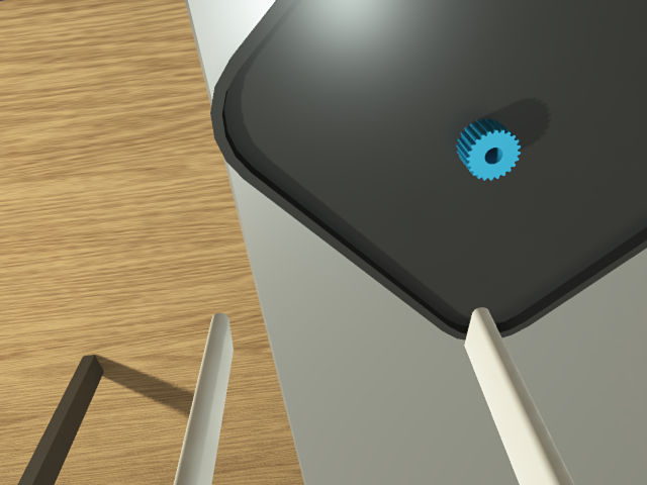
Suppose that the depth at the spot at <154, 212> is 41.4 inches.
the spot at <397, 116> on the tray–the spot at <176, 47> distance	30.9 inches
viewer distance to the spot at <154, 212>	41.4 inches
